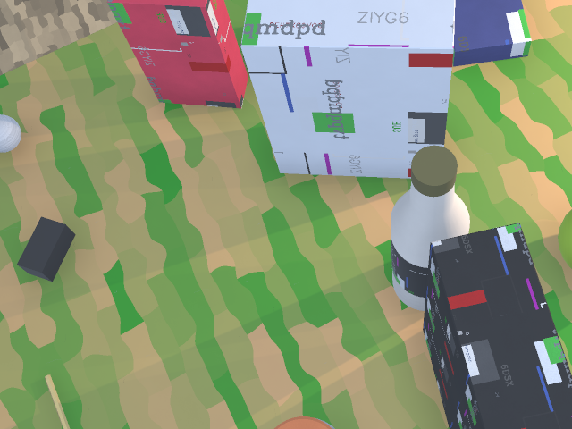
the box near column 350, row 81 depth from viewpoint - 63.1 cm
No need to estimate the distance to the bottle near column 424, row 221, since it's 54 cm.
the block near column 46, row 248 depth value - 72.9 cm
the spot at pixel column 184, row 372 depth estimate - 69.1 cm
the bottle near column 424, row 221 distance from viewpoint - 54 cm
